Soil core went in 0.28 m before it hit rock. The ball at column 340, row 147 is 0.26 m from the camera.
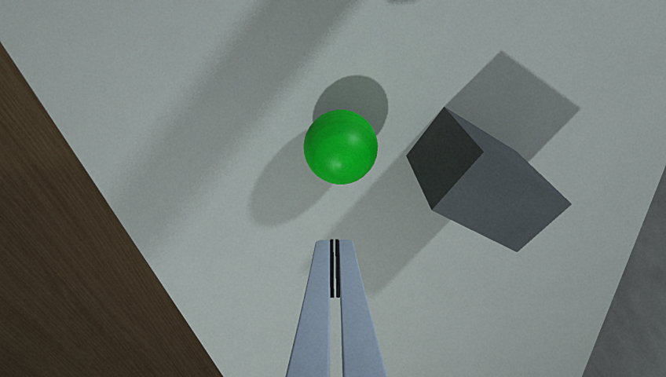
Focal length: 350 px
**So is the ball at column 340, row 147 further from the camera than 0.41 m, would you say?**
No.

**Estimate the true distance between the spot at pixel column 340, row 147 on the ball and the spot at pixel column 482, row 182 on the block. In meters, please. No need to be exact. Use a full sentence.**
Between the spot at pixel column 340, row 147 on the ball and the spot at pixel column 482, row 182 on the block, the distance is 0.1 m.

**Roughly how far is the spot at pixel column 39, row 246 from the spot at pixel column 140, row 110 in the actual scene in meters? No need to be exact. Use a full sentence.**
The spot at pixel column 39, row 246 and the spot at pixel column 140, row 110 are 1.35 m apart.

